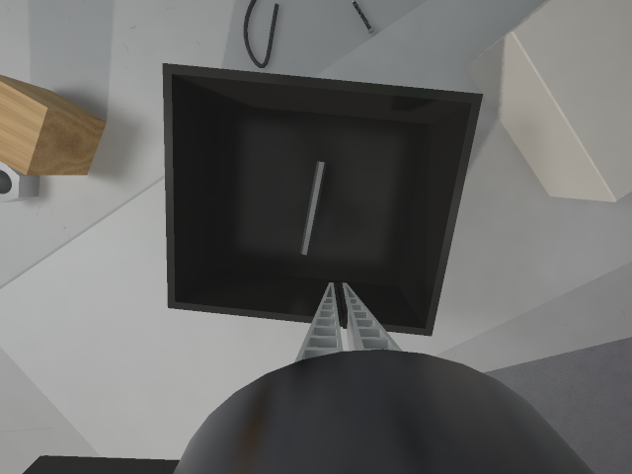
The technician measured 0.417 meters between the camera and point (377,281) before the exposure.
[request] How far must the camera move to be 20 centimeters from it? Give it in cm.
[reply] It works out to 21.7 centimeters.
